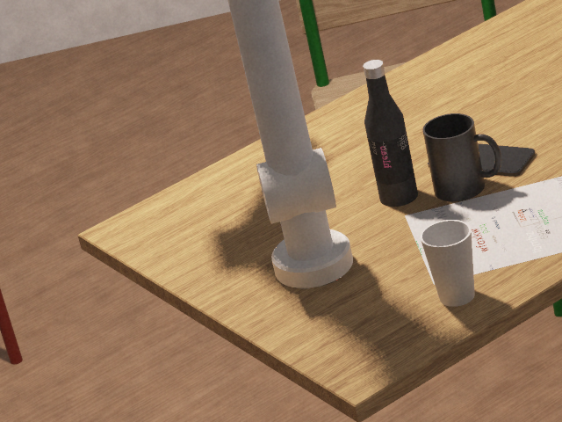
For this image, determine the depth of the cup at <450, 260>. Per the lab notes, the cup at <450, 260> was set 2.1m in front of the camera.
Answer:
2.1m
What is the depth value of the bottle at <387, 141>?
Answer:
approx. 2.3m
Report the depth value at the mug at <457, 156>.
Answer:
approx. 2.3m
